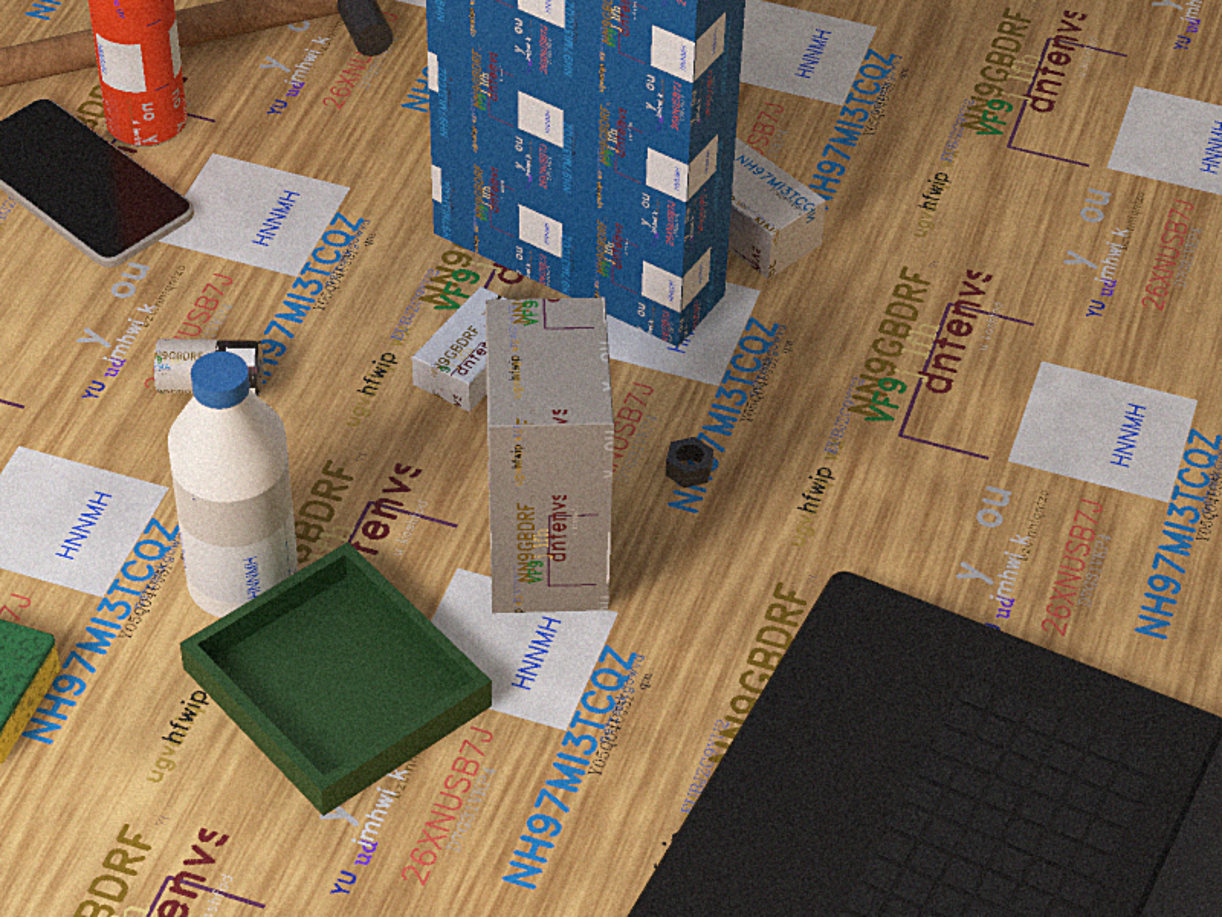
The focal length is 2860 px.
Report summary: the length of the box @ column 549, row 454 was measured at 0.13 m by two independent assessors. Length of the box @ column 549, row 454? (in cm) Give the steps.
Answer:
True size ≈ 13.0 cm (from the question)
So the length is 13.0 cm.
